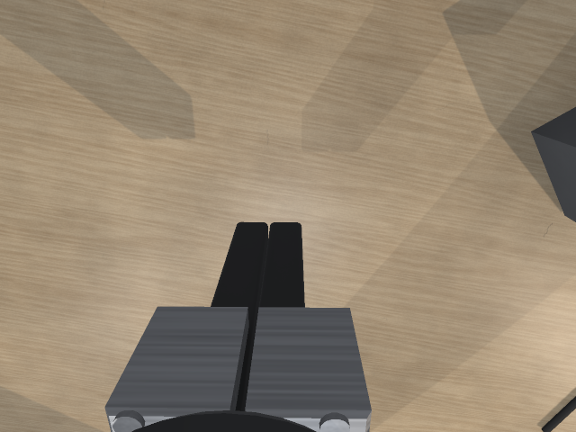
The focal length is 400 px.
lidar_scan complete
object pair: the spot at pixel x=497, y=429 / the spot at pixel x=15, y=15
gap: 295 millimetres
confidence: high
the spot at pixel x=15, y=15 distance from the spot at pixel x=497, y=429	295 millimetres
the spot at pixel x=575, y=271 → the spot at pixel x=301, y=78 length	150 millimetres
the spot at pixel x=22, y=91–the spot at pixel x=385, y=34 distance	138 millimetres
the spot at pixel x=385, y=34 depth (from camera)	142 millimetres
